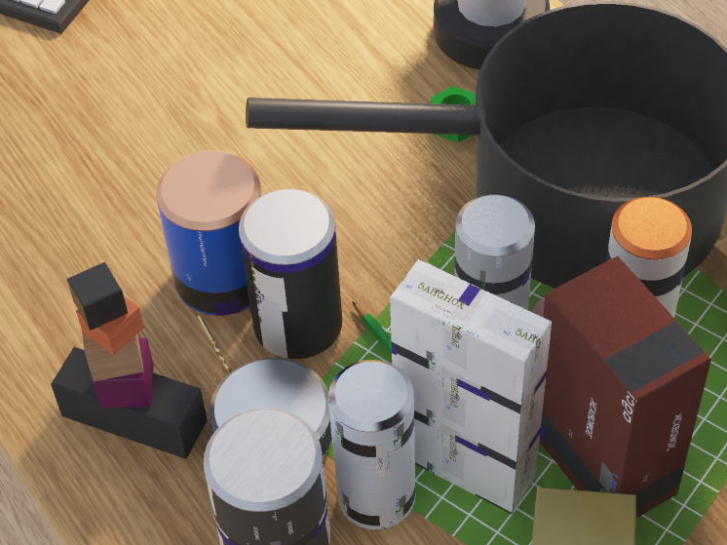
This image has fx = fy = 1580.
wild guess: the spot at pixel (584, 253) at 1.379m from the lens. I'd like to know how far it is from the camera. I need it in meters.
Depth: 1.14m.

